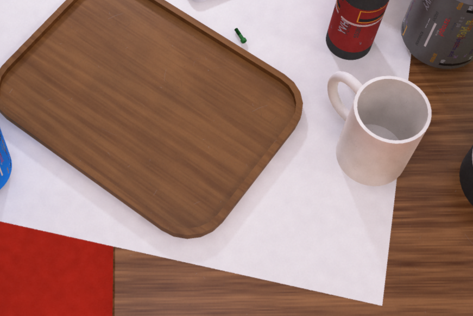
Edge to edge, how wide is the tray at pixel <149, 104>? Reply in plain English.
The width across the tray at pixel <149, 104> works out to 279 millimetres.
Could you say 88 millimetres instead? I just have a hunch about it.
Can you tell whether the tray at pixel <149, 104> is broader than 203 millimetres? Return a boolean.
true
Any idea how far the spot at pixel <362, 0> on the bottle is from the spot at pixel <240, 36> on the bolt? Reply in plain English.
In the real scene, the spot at pixel <362, 0> on the bottle and the spot at pixel <240, 36> on the bolt are separated by 146 millimetres, point to point.
